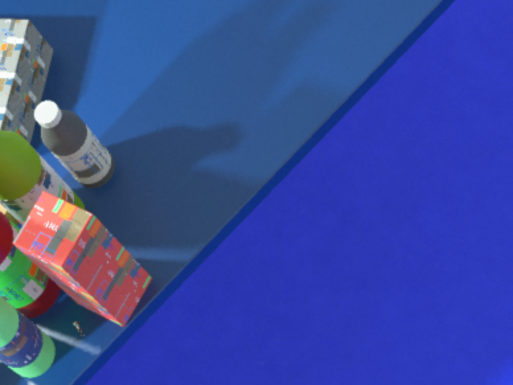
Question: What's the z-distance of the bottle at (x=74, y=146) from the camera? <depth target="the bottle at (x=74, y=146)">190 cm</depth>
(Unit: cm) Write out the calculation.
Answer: Distance ~ 190.0 cm, as given
No estimate is needed, so the answer is 190.0 cm.
